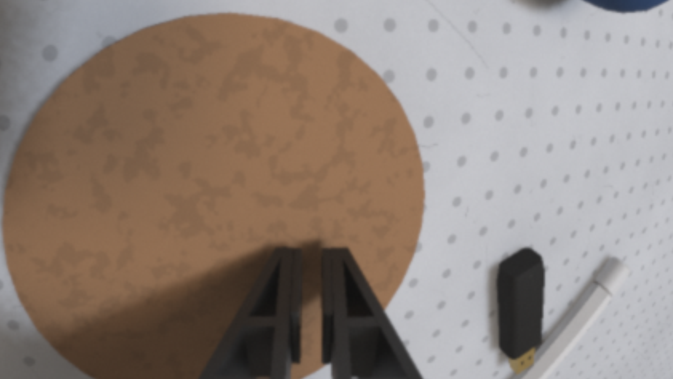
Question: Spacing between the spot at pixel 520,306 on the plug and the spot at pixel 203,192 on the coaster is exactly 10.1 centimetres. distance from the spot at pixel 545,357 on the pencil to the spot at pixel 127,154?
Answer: about 16.3 centimetres

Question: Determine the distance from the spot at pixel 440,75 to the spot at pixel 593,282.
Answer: about 12.2 centimetres

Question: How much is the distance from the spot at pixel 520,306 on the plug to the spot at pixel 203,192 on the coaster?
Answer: 10.1 centimetres

